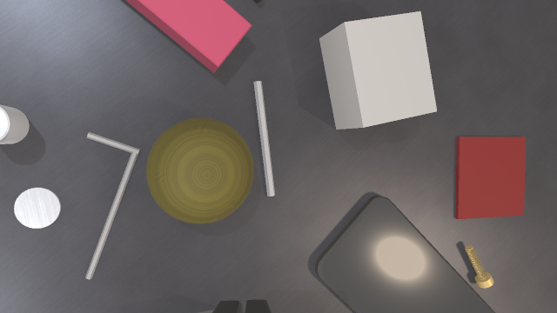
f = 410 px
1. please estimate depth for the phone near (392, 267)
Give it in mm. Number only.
278
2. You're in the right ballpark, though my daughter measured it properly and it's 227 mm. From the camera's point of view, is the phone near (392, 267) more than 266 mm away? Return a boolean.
False
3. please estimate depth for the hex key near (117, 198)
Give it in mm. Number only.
190
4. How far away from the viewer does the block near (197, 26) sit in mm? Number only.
182
